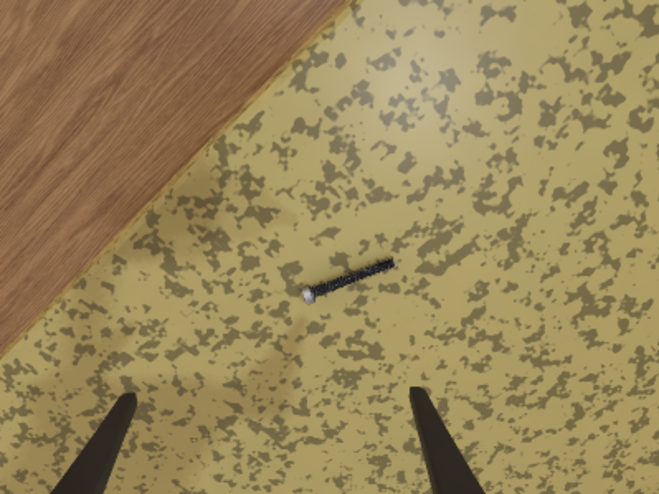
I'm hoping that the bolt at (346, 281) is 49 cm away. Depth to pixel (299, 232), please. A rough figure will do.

21 cm

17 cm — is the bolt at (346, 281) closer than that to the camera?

No

